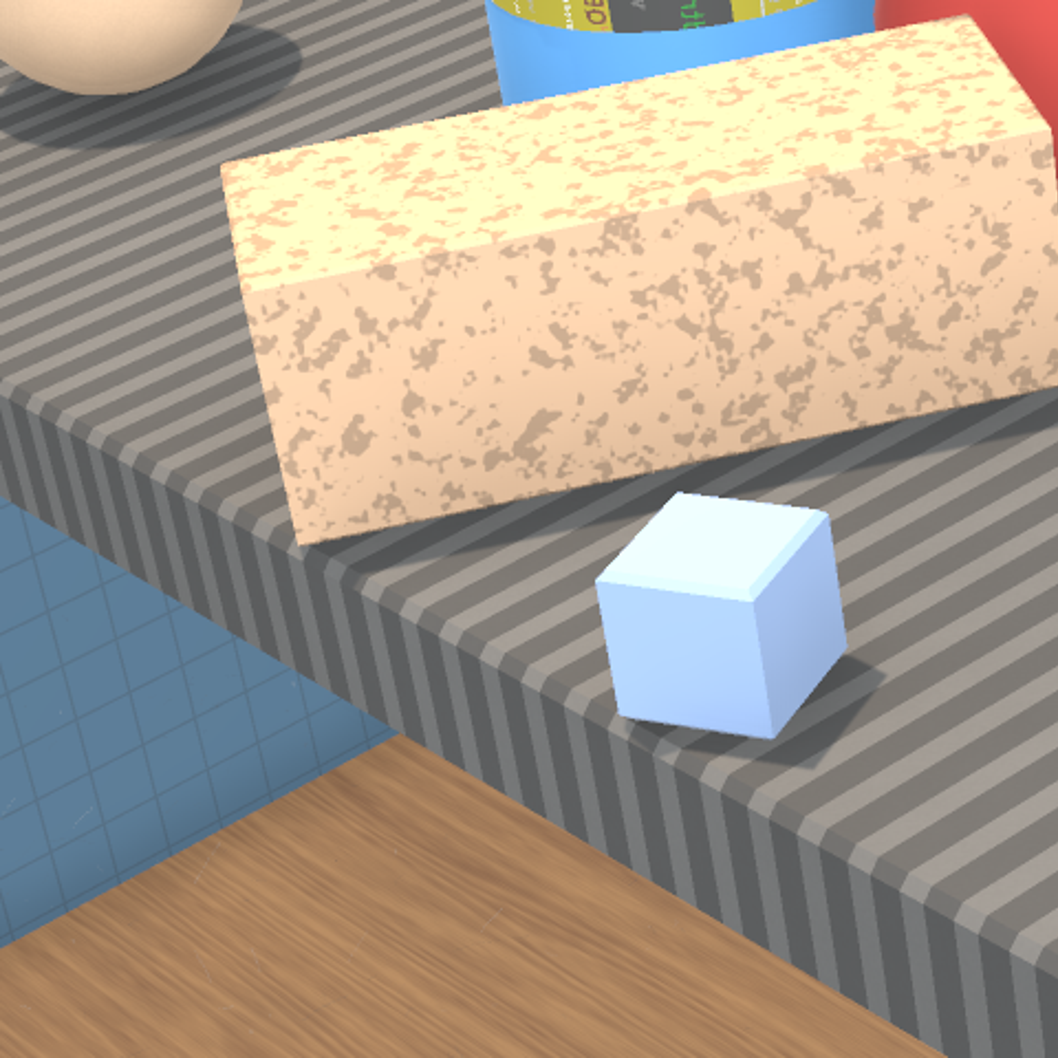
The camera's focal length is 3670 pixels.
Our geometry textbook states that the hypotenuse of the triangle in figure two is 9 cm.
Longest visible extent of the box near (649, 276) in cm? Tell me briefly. Around 13.4 cm long.
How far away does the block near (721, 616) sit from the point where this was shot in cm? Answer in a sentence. The block near (721, 616) sits about 53.2 cm away.
